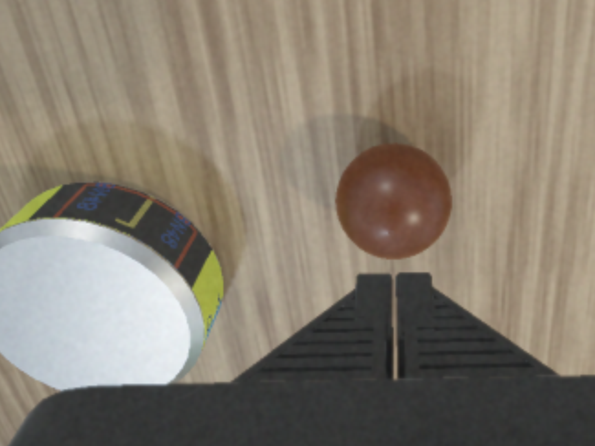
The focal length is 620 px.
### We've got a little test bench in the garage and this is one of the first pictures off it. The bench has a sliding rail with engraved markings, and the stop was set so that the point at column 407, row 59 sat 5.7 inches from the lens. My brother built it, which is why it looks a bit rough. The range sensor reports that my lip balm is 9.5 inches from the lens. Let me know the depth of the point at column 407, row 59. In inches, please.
5.7 inches

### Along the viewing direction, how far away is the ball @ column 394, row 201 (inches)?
~5.3 inches

